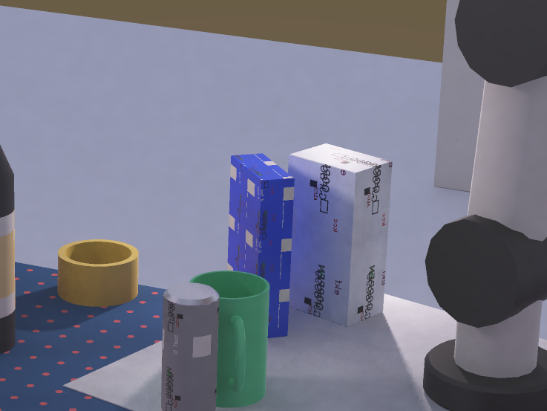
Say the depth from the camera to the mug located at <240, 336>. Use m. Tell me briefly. The depth of the mug located at <240, 336> is 1.75 m.
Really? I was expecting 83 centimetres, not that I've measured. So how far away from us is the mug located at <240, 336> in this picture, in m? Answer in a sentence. The distance from the camera to the mug located at <240, 336> is 1.75 m.
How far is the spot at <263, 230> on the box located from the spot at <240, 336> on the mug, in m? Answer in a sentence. The distance from the spot at <263, 230> on the box to the spot at <240, 336> on the mug is 0.21 m.
